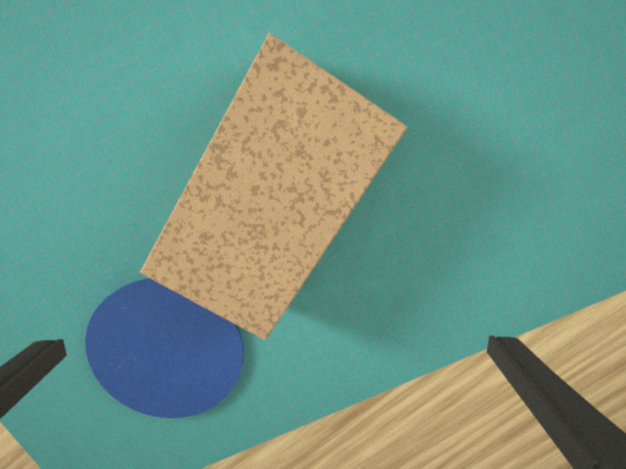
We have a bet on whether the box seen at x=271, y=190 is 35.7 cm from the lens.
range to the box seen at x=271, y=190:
15.2 cm
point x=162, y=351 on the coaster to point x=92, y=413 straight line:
6.7 cm
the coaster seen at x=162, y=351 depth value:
21.1 cm
